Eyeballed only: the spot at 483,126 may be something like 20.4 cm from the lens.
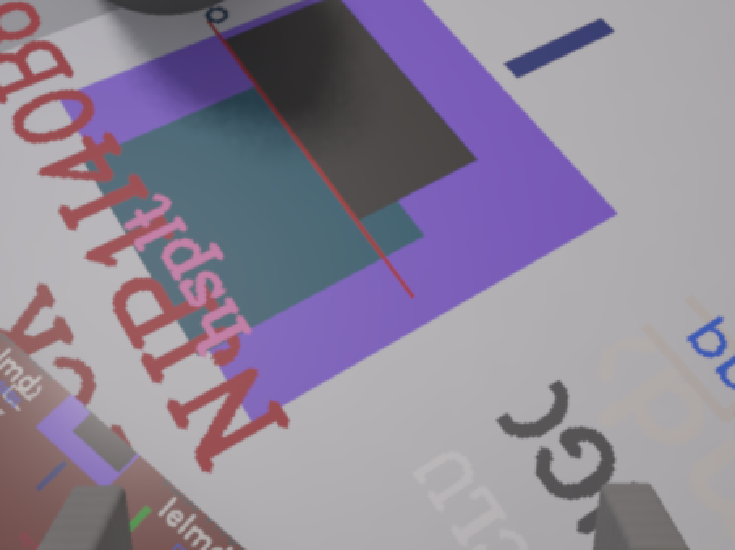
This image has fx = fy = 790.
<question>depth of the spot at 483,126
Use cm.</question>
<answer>22.2</answer>
